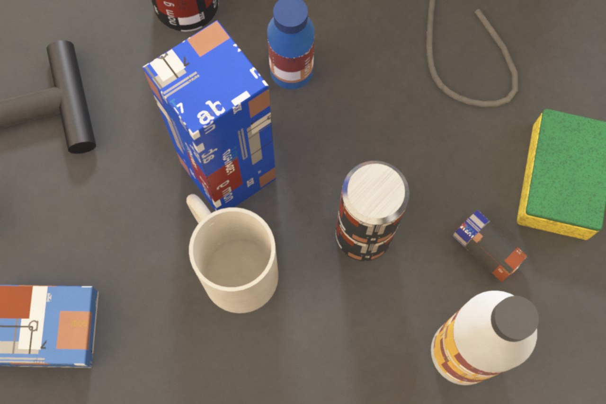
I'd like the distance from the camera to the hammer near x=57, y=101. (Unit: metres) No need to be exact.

0.79 m

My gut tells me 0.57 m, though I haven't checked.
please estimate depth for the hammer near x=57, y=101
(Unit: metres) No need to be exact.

0.79 m

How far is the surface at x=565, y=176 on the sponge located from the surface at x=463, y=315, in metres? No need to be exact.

0.21 m

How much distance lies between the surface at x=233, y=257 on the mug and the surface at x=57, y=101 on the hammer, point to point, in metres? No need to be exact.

0.23 m

